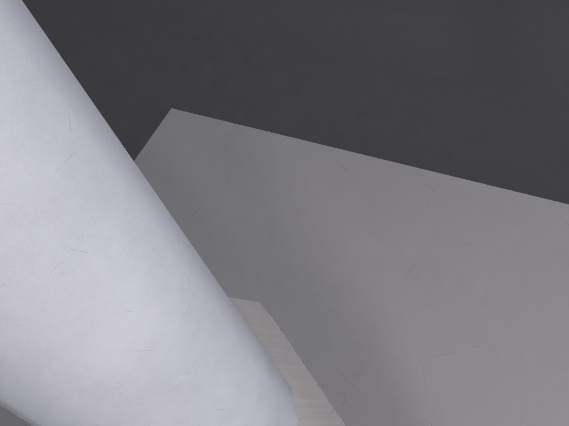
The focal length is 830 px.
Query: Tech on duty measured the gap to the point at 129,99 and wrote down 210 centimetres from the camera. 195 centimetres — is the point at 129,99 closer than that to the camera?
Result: no
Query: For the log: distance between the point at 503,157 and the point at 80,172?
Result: about 167.9 centimetres
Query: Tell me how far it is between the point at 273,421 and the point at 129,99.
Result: about 177 centimetres
